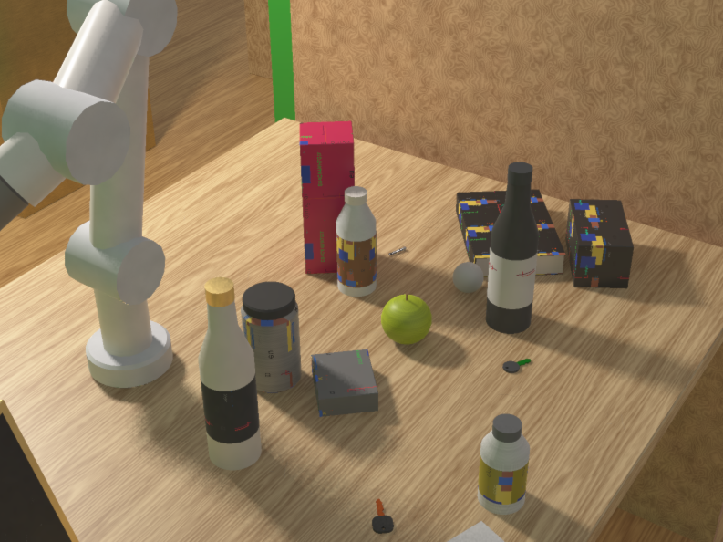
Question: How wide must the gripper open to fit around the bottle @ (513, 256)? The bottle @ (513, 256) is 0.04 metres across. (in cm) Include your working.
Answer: Actual size ≈ 4.0 cm, as given
So the width is 4.0 cm.
